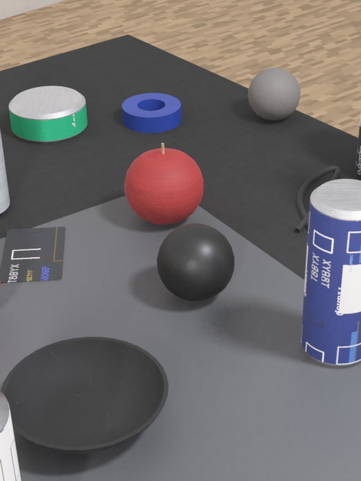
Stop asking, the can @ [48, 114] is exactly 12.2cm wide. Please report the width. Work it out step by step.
Physical size = 12.2 cm (from the question)
There's nothing to calculate: the width is 12.2 cm.
